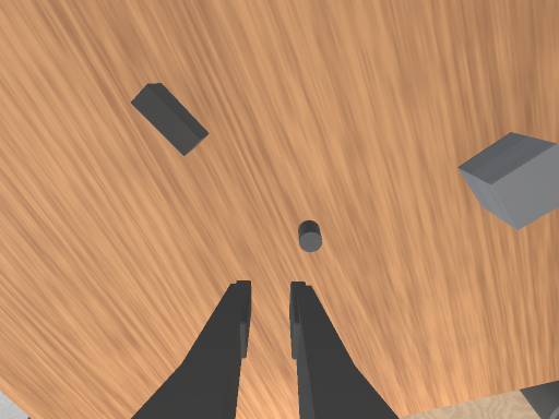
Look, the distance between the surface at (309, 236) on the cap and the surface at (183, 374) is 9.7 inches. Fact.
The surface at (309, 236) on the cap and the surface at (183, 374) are 9.7 inches apart.
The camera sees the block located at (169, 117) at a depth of 11.2 inches.
